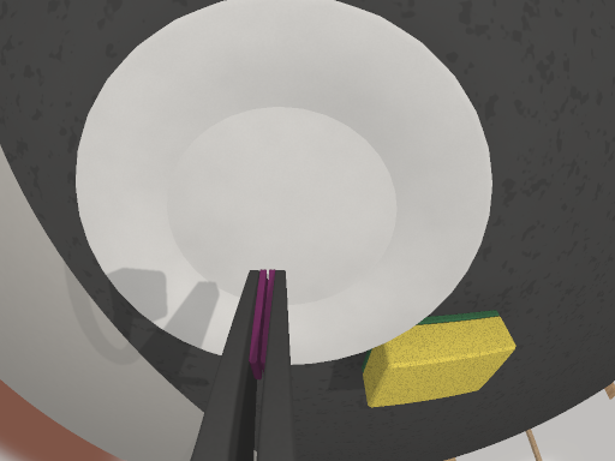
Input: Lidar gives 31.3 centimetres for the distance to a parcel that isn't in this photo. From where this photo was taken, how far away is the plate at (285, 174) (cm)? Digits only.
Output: 13.2
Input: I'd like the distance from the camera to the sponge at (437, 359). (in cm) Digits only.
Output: 16.8
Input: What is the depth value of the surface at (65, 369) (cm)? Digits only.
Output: 160.8
